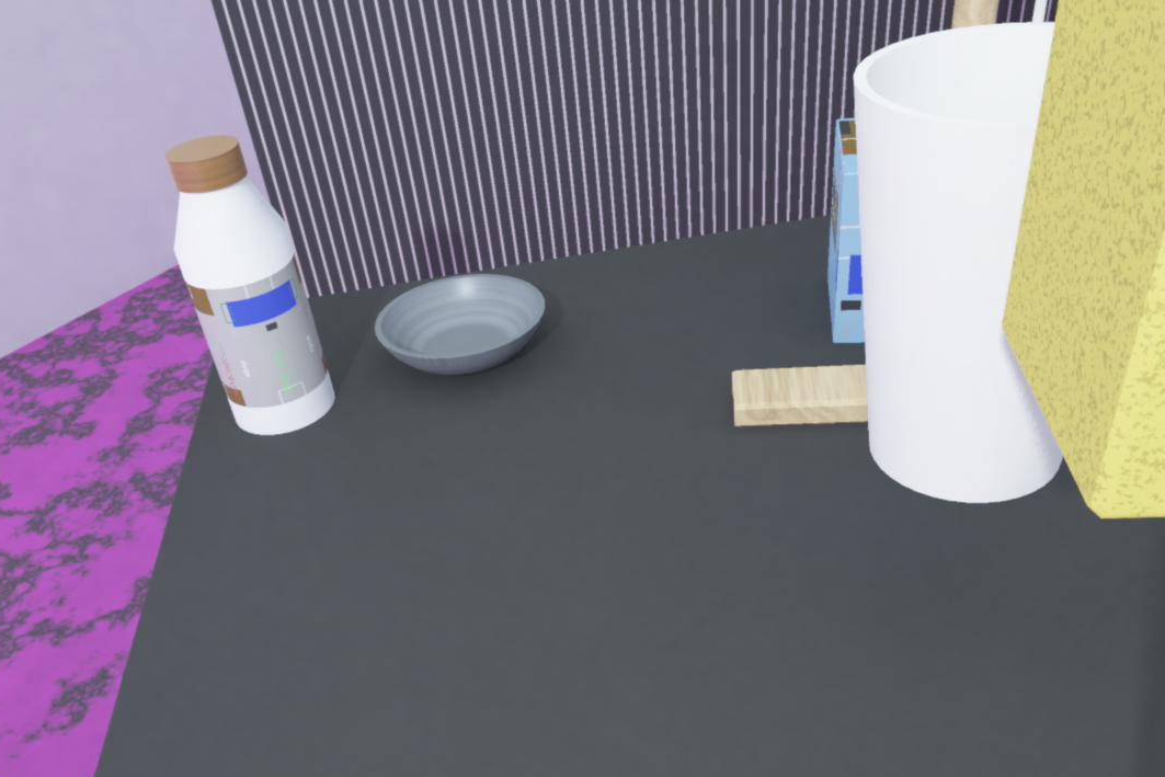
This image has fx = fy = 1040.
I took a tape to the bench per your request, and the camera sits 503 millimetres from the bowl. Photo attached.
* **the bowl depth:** 503 millimetres
